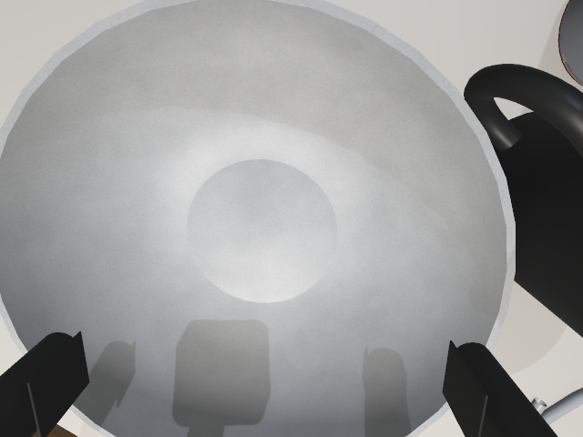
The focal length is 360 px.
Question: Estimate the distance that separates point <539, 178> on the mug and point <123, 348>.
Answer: 190 millimeters

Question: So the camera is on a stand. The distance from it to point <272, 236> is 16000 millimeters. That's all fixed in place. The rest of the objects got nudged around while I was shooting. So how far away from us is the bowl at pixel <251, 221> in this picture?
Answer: 185 millimeters

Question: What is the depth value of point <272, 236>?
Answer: It looks closer to 187 millimeters, so I'd double-check that 16000 millimeters.

